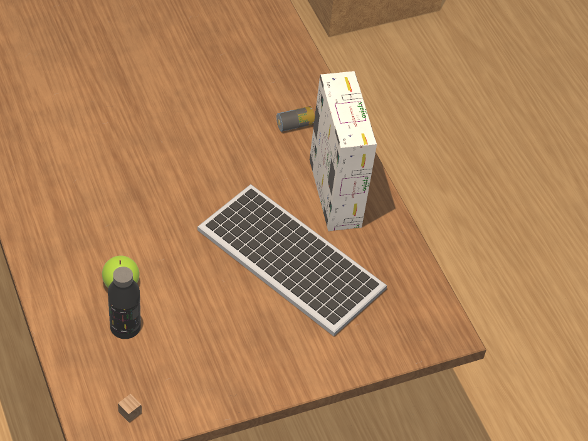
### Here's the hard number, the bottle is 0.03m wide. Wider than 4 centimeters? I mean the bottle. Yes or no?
no

